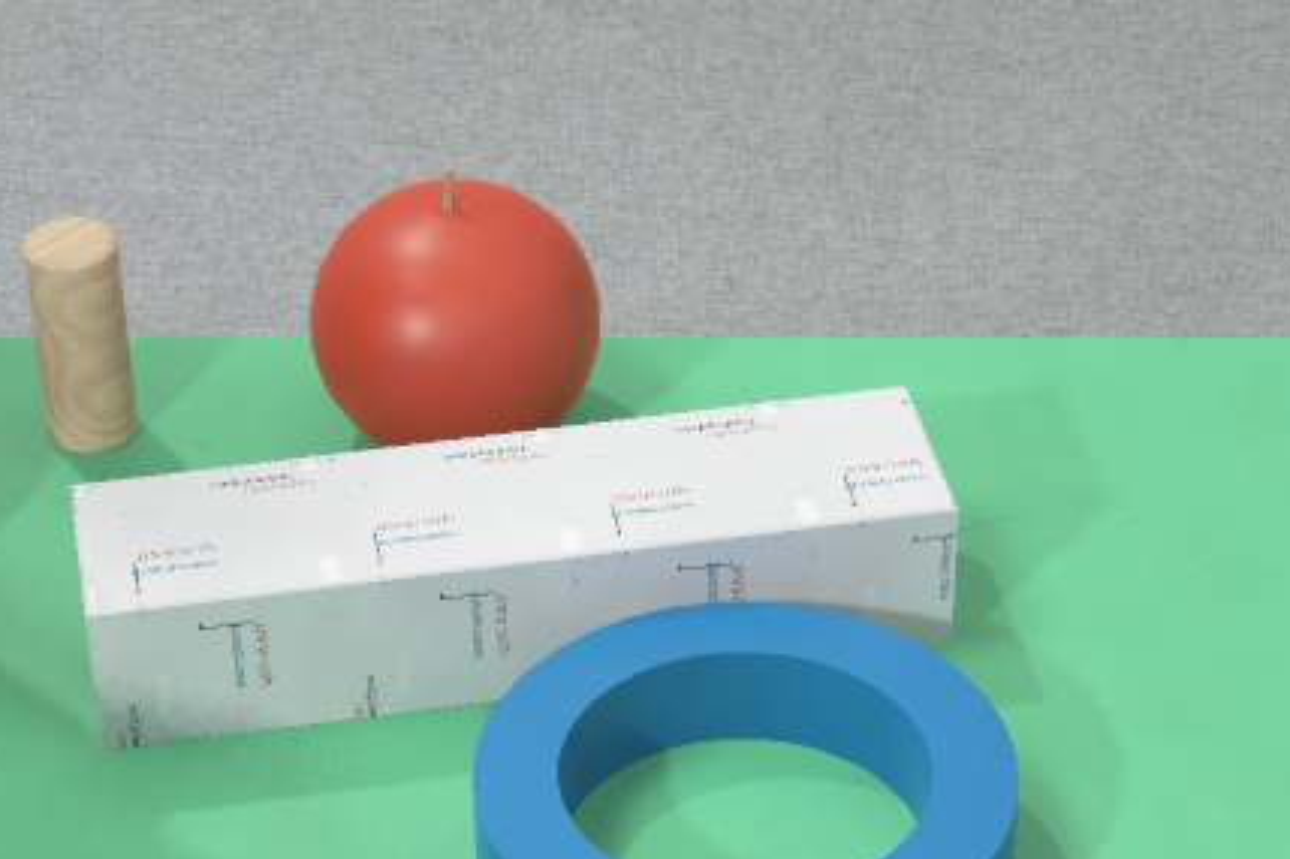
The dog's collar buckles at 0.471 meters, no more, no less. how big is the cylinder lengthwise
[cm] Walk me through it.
Depth ≈ 86.5 cm
Edge pixels: (65, 217), (98, 450)
Span in pixels = sqrt((98 - 65)^2 + (450 - 217)^2) = 235 px
Focal length ≈ 3680 px
Actual span = depth * span in pixels / focal length = 86.5 * 235 / 3680 = 5.5 cm
